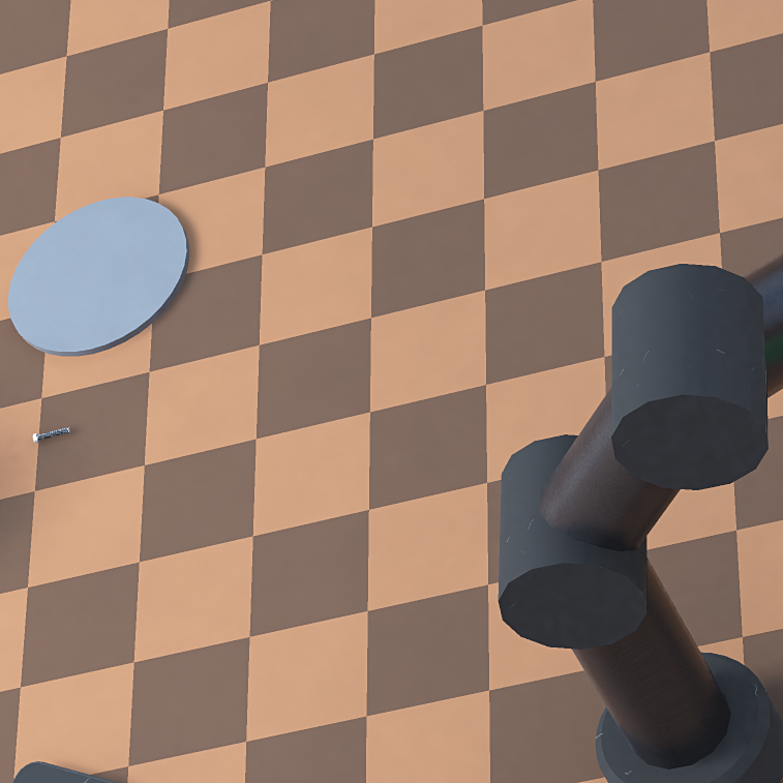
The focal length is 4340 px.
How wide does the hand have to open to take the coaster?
0.1 m.

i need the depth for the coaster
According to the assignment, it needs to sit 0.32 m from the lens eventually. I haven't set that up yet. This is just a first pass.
2.24 m.

